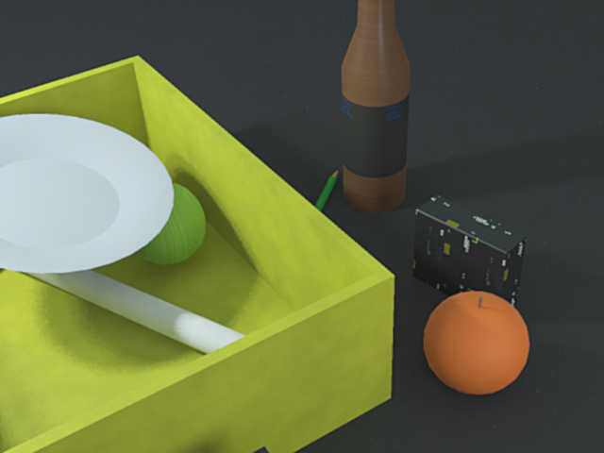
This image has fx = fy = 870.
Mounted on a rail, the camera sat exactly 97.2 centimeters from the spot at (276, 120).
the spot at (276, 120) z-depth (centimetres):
97.2
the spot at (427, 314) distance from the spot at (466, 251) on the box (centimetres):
6.4
